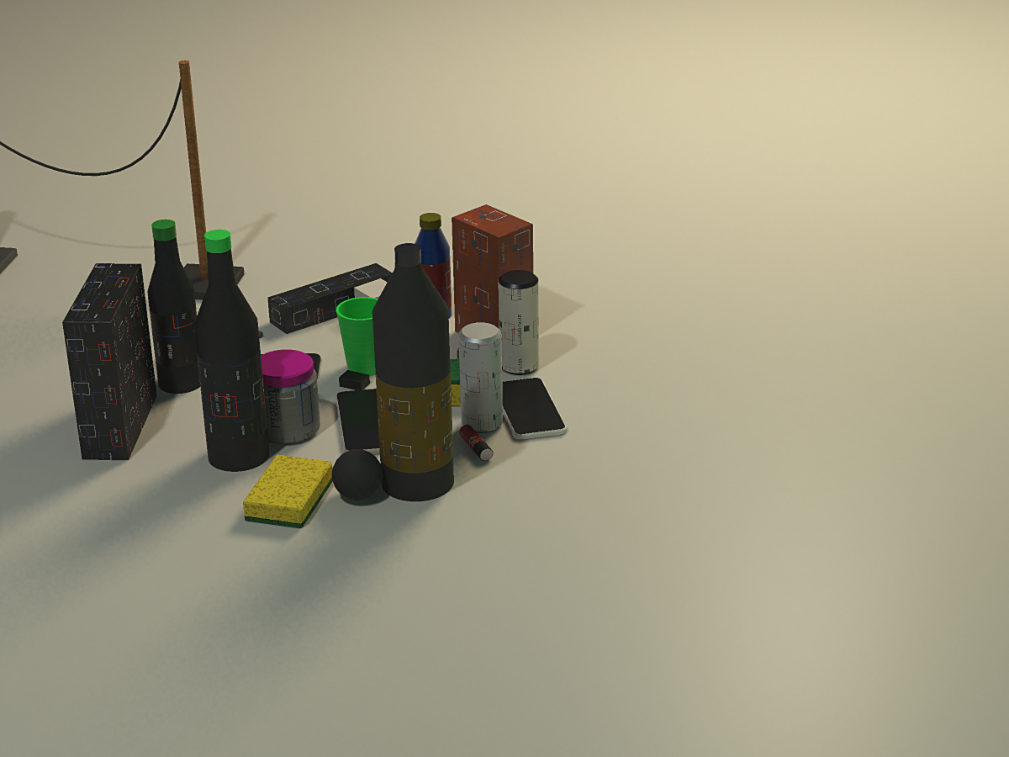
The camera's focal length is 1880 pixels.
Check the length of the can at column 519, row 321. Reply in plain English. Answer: The true length of the can at column 519, row 321, not its pixel size, is 0.14 meters.
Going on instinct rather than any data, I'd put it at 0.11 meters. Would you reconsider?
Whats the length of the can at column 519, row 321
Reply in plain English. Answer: The span of the can at column 519, row 321 along its longest direction is 0.14 meters.
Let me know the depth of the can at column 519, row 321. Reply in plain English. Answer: Relative to the camera, the can at column 519, row 321 sits at a depth of 2.46 meters.
